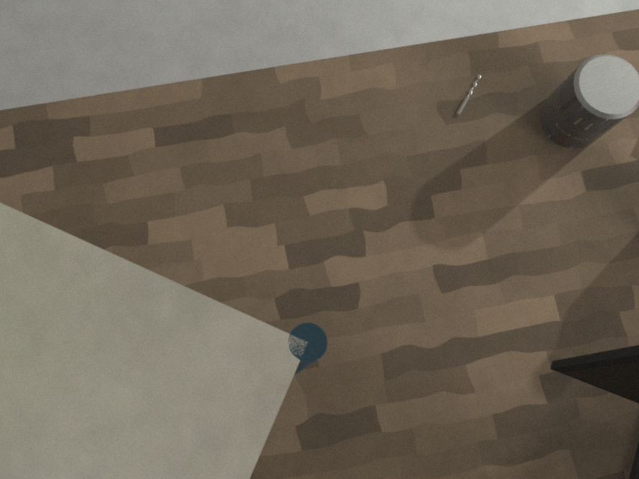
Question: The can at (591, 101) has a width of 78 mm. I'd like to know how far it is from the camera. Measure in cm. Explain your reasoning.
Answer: True span = 7.8 cm (your figure)
Edges: (567, 78), (614, 125)
Apparent span = √((614 - 567)² + (125 - 78)²) = 66 px
Focal length ≈ 850 px
Depth = focal length × true span / apparent span = 850 × 7.8 / 66 = 100.5 cm
